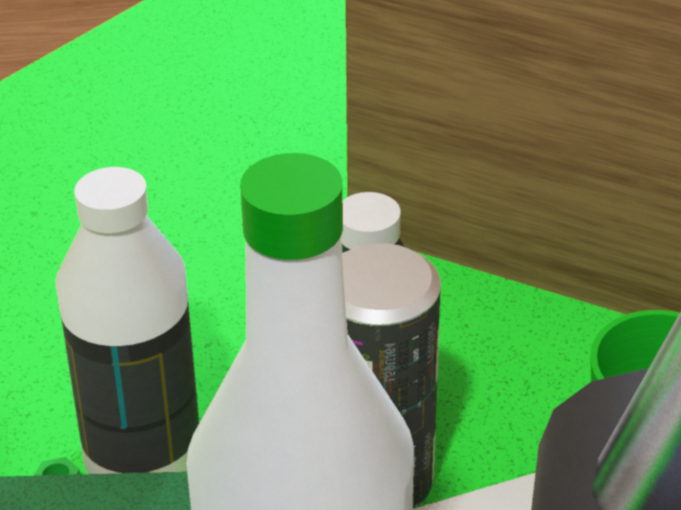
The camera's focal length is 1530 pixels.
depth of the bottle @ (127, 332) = 67.4 cm
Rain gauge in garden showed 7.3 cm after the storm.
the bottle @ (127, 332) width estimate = 5.5 cm
